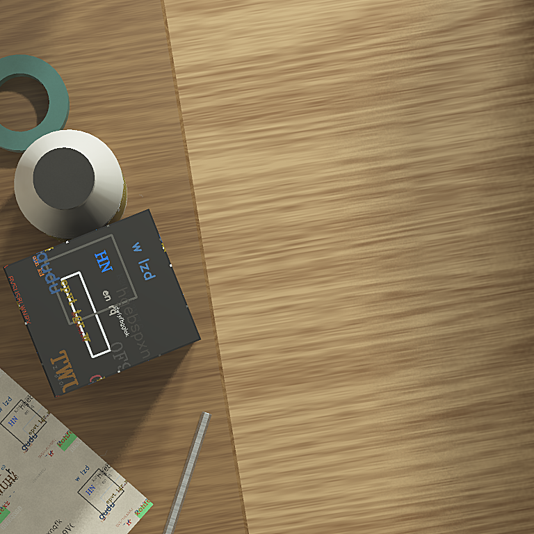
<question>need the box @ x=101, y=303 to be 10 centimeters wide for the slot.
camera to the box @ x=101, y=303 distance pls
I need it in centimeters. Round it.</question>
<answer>117</answer>
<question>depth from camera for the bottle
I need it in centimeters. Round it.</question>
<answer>120</answer>
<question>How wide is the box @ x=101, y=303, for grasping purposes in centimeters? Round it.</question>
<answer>7</answer>
